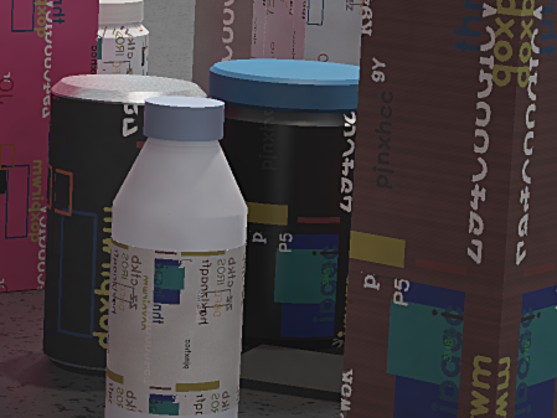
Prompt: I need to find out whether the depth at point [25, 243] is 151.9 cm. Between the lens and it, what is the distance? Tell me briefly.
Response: Close to 115.6 cm.

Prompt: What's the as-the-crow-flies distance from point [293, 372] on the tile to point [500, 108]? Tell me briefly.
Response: 18.5 cm or so.

